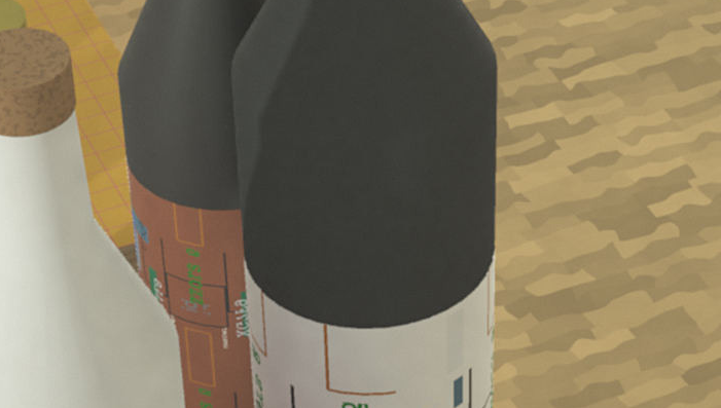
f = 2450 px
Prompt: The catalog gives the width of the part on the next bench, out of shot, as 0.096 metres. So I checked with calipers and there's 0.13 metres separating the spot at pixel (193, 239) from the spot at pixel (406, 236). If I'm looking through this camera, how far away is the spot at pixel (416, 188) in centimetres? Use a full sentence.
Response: The spot at pixel (416, 188) sits 85.6 cm from the camera.

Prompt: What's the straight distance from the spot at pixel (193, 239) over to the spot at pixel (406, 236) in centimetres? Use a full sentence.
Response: The vector from the spot at pixel (193, 239) to the spot at pixel (406, 236) has a length of 13 cm.

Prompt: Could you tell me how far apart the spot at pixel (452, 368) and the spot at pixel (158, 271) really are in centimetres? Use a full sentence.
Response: The distance from the spot at pixel (452, 368) to the spot at pixel (158, 271) is 14.1 cm.

